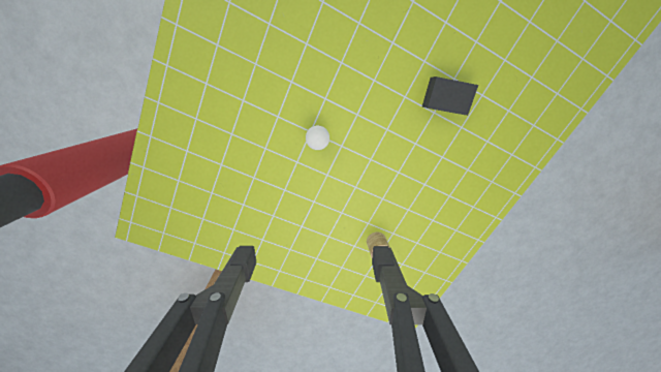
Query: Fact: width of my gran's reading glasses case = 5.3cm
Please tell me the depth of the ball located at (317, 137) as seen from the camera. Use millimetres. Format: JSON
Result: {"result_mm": 369}
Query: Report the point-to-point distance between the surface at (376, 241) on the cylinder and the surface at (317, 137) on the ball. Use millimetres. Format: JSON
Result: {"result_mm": 210}
